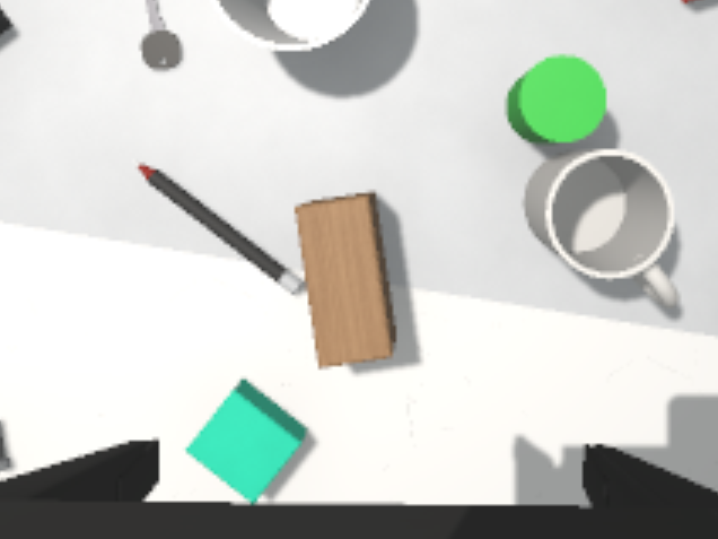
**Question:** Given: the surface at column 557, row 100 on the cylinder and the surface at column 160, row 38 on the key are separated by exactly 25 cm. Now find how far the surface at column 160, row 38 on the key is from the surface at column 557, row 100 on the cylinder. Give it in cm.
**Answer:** 25 cm

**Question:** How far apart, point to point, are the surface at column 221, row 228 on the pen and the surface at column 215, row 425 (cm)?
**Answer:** 11.6 cm

